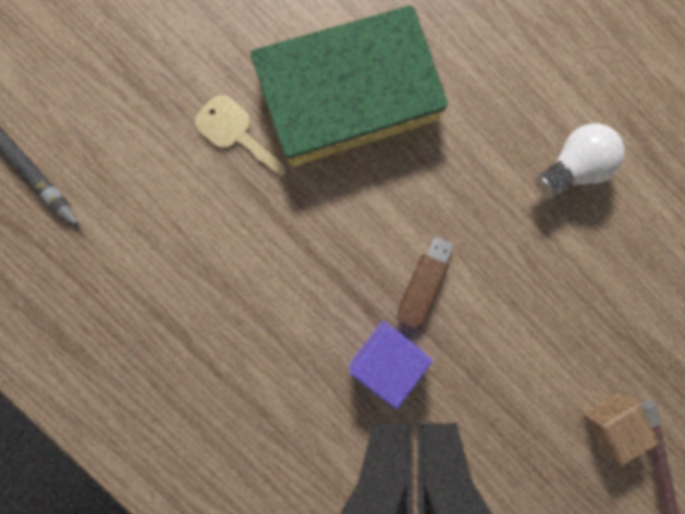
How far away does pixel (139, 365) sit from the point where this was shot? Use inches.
12.5 inches, roughly.

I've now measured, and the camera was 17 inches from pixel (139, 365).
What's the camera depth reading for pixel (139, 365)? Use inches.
From what you told me, 17 inches.

